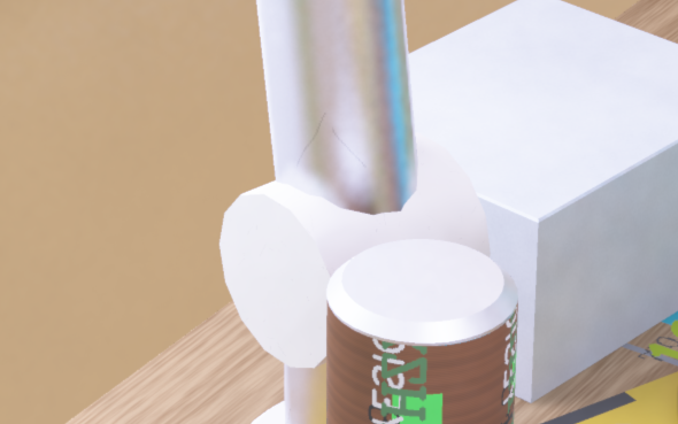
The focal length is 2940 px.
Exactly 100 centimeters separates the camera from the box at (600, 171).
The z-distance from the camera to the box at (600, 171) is 100 centimeters.
